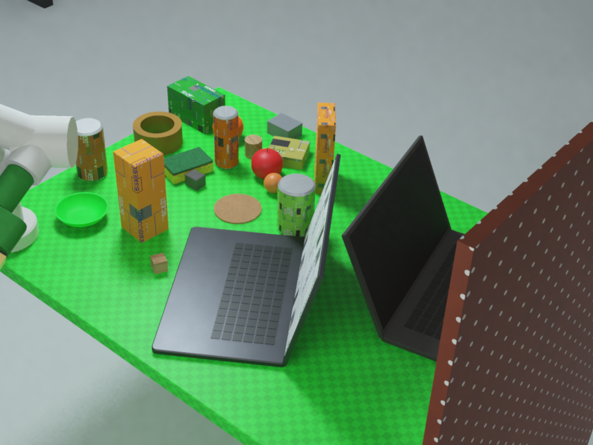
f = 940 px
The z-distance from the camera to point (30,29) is 4.04 m.
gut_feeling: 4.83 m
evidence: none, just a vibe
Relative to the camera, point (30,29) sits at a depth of 4.04 m.
